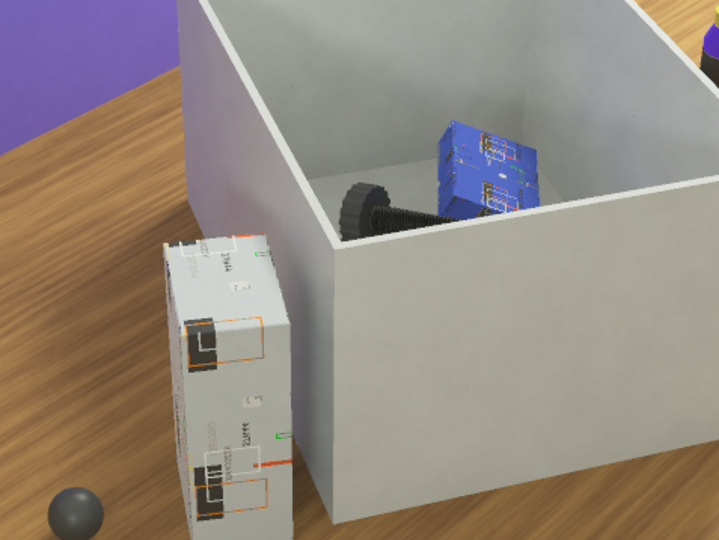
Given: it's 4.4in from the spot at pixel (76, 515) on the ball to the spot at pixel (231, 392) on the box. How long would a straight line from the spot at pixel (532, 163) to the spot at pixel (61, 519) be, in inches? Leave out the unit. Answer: 14.2
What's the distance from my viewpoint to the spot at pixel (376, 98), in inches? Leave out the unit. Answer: 44.1
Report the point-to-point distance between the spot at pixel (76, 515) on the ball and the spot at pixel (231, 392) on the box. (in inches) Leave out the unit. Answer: 4.4
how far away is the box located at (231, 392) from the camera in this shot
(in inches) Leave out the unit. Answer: 31.9
